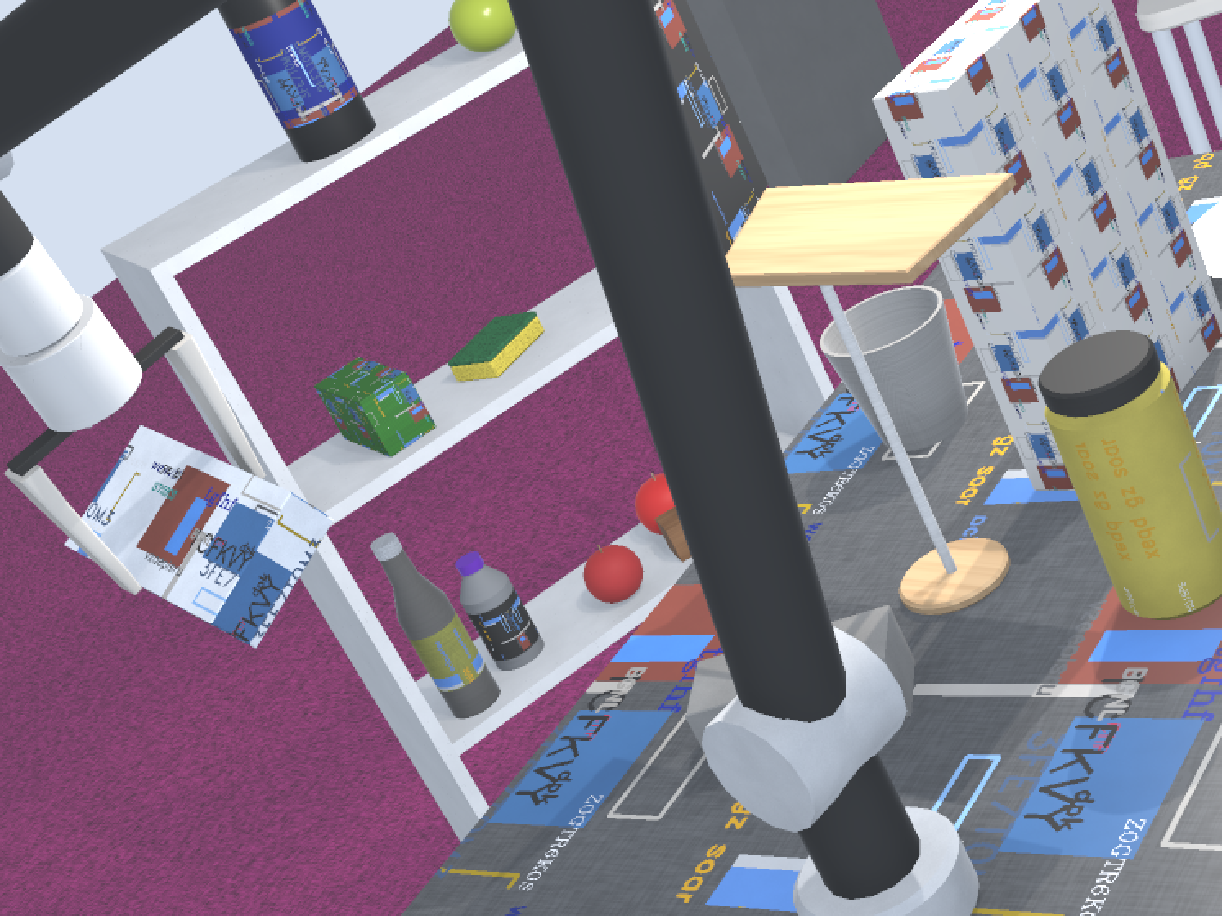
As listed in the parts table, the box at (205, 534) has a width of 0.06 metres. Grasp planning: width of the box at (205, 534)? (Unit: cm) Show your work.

Physical size = 6.0 cm (from the question)
Answer: 6.0 cm
